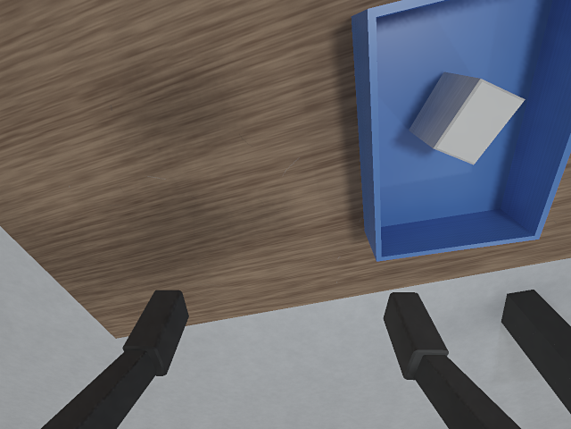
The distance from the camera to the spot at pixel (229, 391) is 2309 millimetres.
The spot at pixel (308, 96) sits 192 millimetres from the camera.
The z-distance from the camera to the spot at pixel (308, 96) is 192 millimetres.
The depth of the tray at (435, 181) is 223 millimetres.
